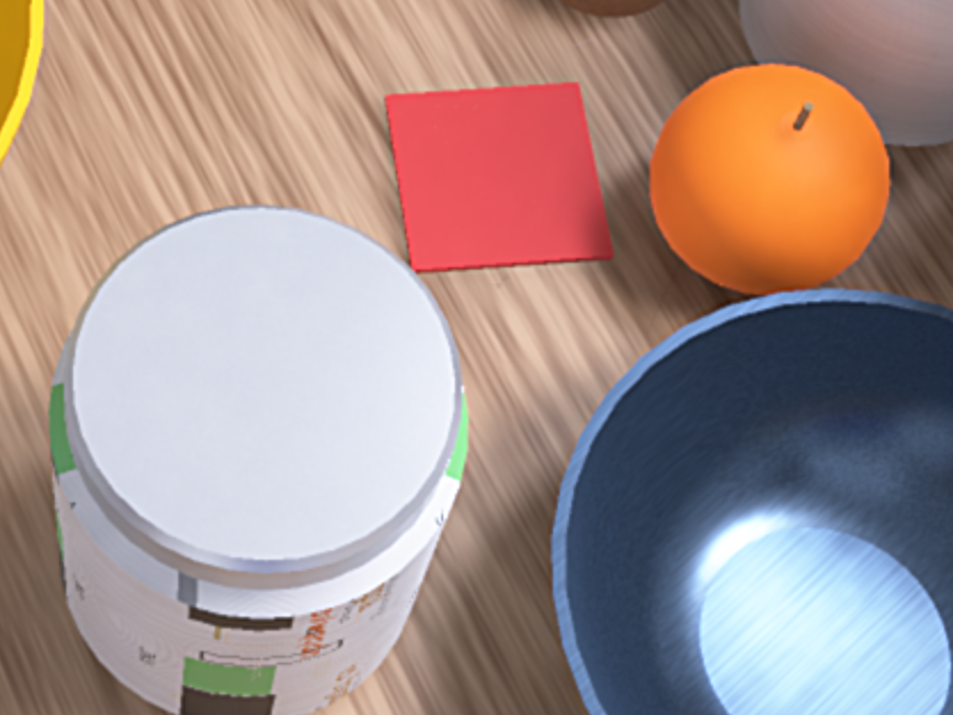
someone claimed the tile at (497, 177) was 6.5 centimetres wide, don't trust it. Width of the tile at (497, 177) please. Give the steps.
Depth ≈ 59.1 cm
Opposite edges: (397, 184), (596, 170)
Size in pixels = √((596 − 397)² + (184 − 170)²) = 199 px
Focal length ≈ 2170 px
True size = depth × size in pixels ÷ focal length = 59.1 × 199 ÷ 2170 = 5.4 cm
